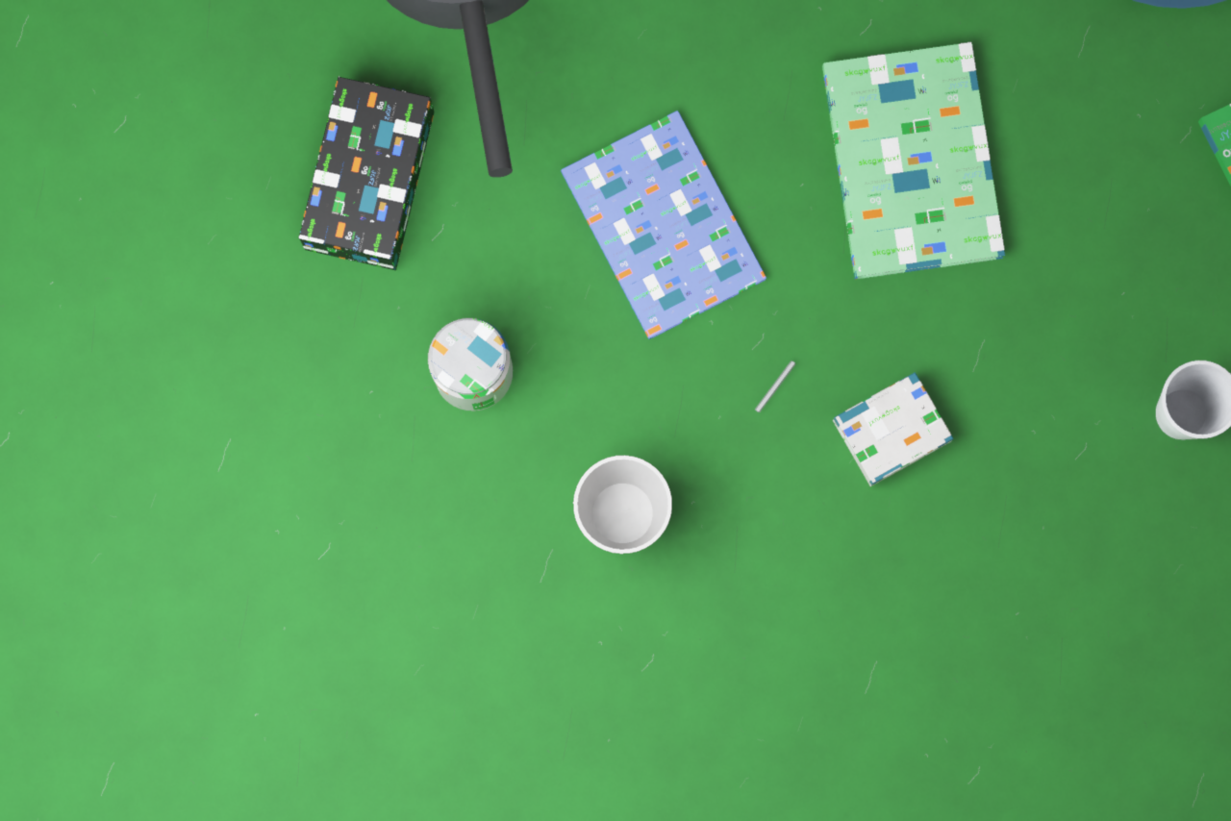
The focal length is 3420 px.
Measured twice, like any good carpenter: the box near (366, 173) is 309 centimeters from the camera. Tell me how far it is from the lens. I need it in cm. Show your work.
Distance ≈ 309.0 cm (your figure)
There's nothing to calculate: the depth is 309.0 cm.
